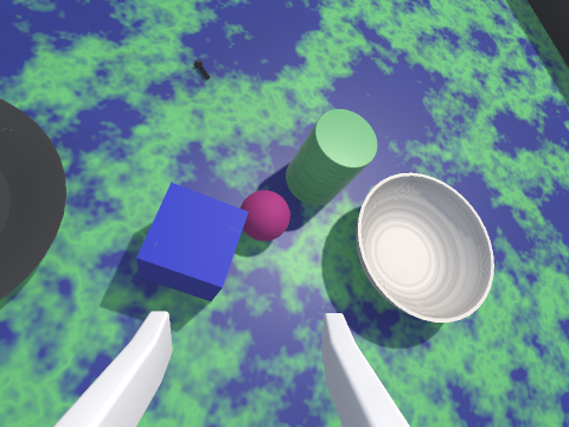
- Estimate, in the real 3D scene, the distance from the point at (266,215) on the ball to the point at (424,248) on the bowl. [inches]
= 6.9
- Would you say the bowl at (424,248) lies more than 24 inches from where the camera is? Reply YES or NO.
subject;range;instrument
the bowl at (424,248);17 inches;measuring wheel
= NO.
